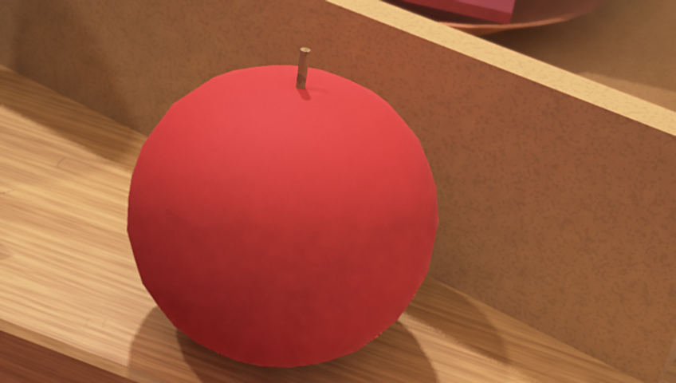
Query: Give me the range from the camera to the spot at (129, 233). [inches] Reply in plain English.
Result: It's 11in away.
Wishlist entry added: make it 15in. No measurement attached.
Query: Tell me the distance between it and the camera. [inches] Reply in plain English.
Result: 11in, roughly.
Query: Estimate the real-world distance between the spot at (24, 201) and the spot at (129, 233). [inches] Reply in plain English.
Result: ~3in
